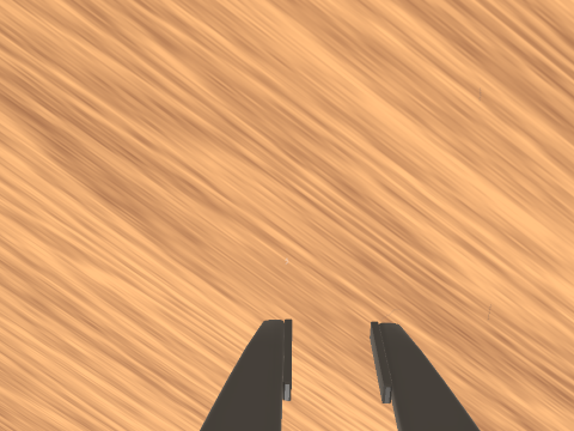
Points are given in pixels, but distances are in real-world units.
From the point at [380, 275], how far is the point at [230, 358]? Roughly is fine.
3 inches.
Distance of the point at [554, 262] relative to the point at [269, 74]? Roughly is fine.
5 inches.
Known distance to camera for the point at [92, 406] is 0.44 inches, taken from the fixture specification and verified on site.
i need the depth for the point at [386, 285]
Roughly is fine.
9 inches.
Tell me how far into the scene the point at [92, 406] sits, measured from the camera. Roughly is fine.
About 11 inches, going by the photo. Is 0.44 inches a typo?
